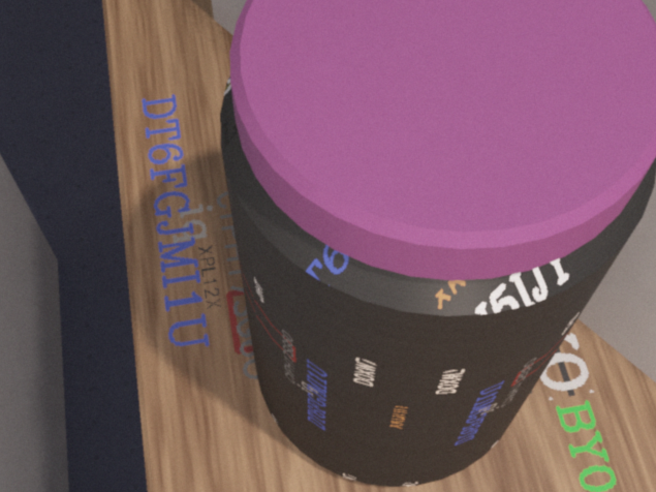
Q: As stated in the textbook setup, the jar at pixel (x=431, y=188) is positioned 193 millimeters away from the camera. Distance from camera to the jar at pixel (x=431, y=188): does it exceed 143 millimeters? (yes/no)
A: Yes.
